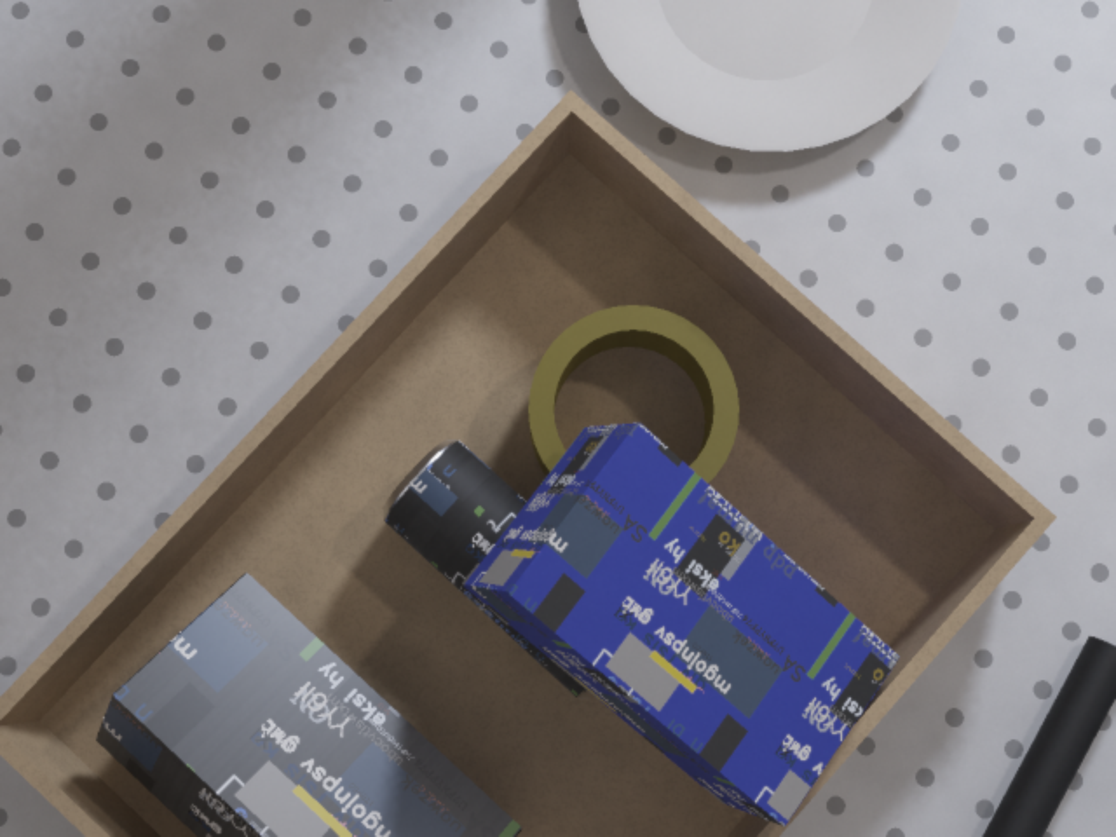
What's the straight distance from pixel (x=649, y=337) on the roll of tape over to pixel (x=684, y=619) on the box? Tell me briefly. Straight line: 159 mm.
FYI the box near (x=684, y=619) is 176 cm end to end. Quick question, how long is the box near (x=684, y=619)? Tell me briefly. It looks closer to 176 mm, so I'd double-check that 176 cm.
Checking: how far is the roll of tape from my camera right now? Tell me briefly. 866 mm from the camera.
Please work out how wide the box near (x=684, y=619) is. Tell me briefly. 104 mm
